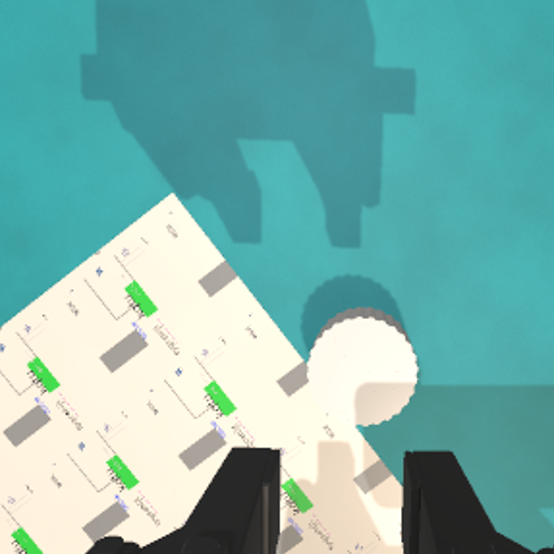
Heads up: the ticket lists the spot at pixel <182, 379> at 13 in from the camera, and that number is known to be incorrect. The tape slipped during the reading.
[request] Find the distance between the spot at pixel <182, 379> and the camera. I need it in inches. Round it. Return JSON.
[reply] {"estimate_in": 10}
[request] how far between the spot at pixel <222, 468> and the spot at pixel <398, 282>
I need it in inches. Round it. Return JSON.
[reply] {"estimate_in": 6}
